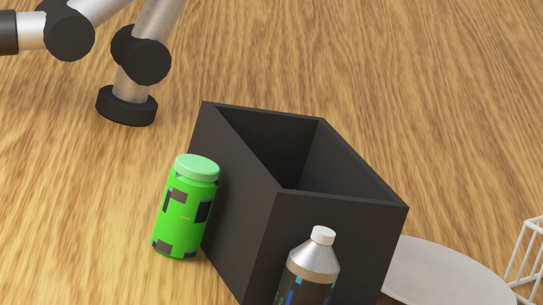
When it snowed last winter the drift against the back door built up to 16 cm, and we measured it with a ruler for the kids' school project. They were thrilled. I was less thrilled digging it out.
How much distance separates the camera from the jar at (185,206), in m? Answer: 2.14 meters
